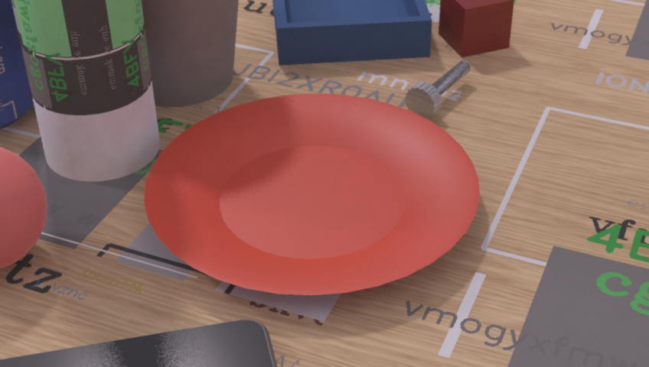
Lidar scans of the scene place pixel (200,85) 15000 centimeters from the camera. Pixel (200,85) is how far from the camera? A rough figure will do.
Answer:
It looks closer to 57 centimeters, so I'd double-check that 15000 centimeters.
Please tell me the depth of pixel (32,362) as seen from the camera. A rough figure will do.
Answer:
41 centimeters.
